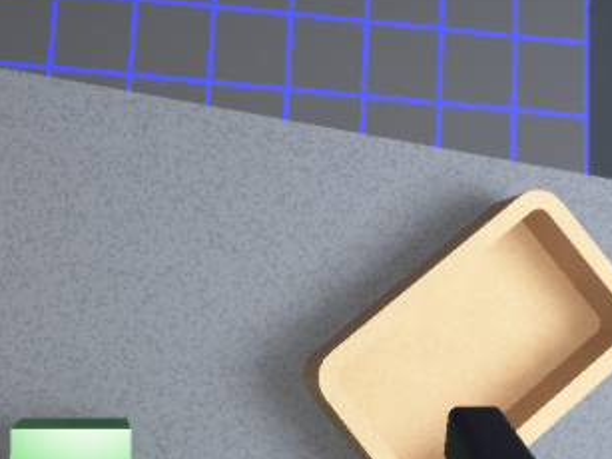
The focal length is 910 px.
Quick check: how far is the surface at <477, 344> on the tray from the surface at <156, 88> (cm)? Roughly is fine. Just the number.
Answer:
15
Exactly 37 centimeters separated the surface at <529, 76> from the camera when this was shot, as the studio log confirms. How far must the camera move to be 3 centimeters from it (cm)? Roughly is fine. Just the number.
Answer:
34
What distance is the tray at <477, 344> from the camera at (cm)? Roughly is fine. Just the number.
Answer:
35
